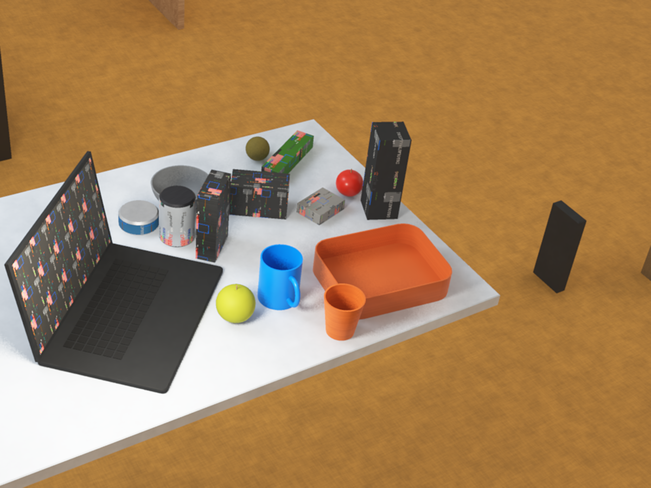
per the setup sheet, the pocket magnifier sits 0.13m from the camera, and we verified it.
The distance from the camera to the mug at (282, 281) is 2.02m.
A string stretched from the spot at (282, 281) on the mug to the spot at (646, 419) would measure 1.62m.
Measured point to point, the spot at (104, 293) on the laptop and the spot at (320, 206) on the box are 0.53m apart.
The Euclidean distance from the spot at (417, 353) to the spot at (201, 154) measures 1.16m.
